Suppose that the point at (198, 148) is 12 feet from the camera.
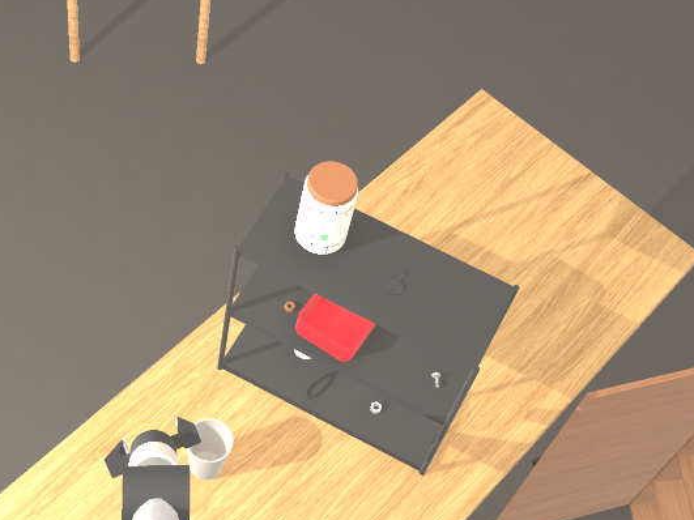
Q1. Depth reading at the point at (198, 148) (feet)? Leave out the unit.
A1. 12

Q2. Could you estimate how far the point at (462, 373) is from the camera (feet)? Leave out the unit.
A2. 7.4

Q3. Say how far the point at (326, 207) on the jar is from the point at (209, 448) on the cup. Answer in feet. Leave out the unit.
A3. 2

